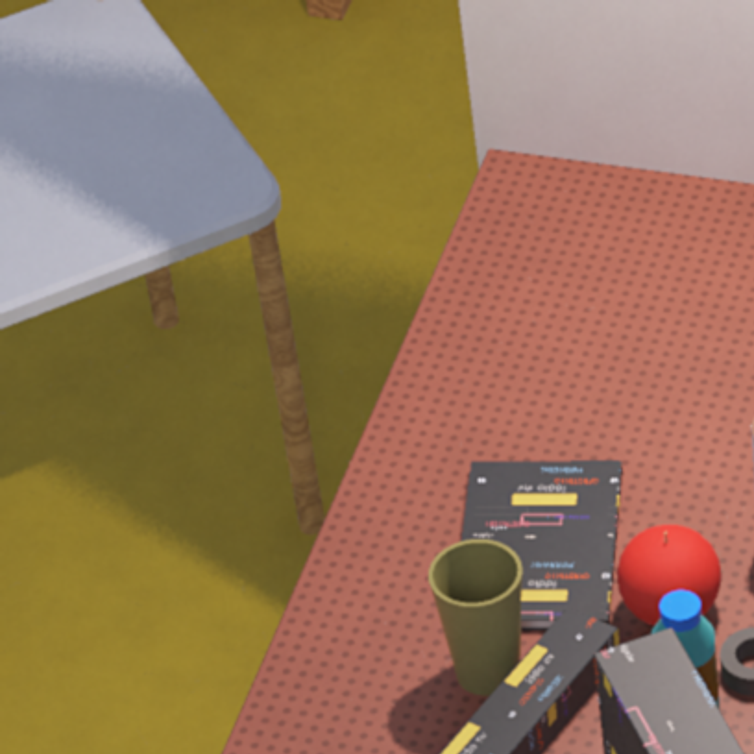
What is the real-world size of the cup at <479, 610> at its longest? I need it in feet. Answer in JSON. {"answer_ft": 0.4}
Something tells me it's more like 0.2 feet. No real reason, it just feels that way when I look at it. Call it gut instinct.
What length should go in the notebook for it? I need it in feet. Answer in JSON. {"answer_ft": 0.4}
